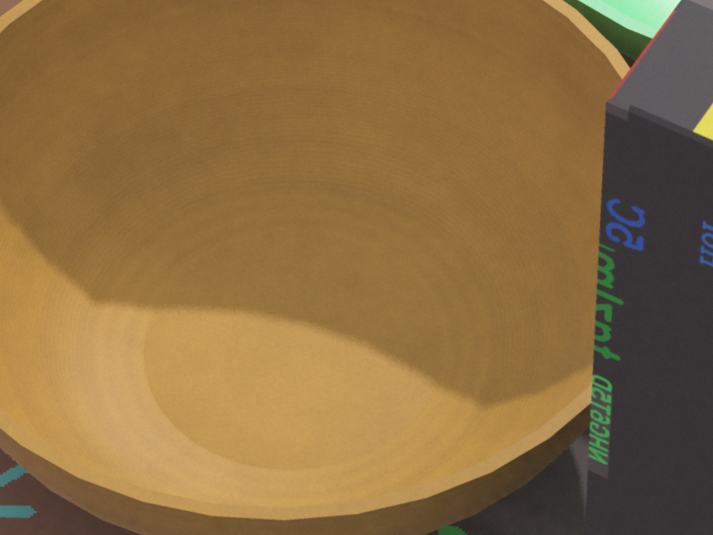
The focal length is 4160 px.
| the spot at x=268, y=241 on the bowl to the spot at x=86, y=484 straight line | 118 millimetres. |
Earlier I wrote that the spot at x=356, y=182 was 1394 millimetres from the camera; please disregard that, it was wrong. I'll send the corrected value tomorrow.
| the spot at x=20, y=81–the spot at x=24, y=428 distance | 84 millimetres. |
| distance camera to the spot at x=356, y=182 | 935 millimetres. |
